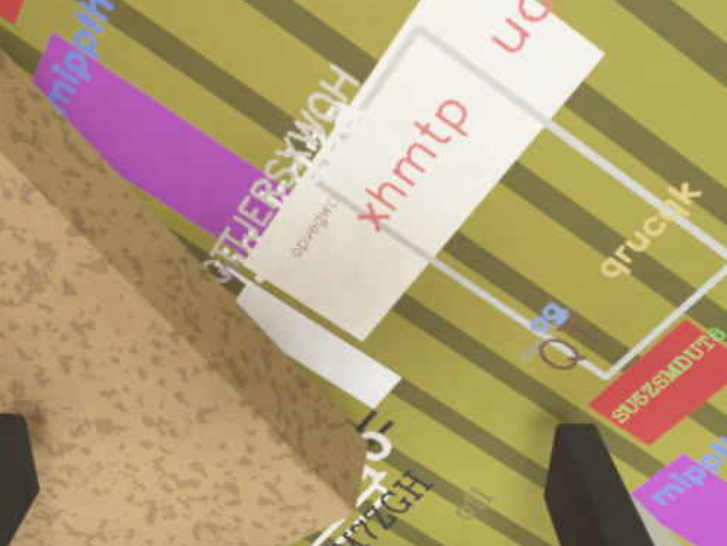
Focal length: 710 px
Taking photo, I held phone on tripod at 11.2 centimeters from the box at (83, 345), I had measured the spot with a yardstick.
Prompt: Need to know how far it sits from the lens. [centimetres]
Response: The z-distance from the camera to the box at (83, 345) is 11.2 centimeters.

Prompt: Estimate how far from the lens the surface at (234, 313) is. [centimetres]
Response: The camera is separated from the surface at (234, 313) by 12.3 centimeters.

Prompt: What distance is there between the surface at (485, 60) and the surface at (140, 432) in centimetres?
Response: Taking depth into account, the surface at (485, 60) and the surface at (140, 432) are 8.1 centimeters apart.

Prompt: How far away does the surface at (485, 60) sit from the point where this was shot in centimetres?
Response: Relative to the camera, the surface at (485, 60) sits at a depth of 10.1 centimeters.

